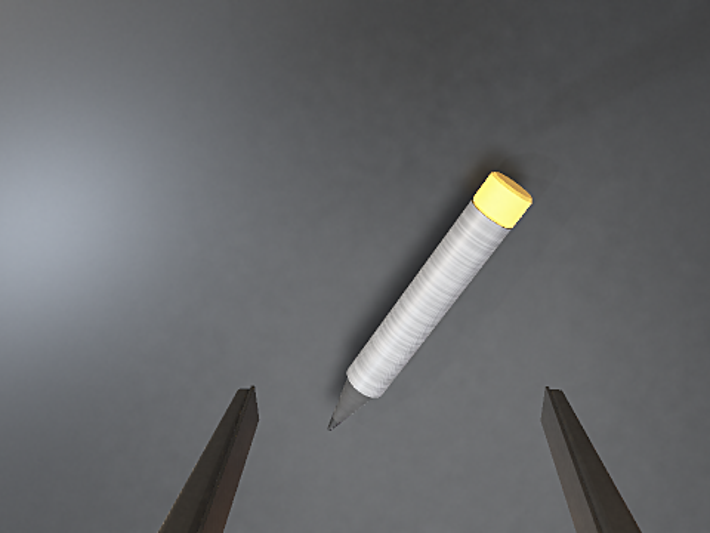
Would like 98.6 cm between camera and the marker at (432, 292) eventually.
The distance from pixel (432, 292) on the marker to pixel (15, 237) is 14.2 cm.
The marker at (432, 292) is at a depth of 18.8 cm.
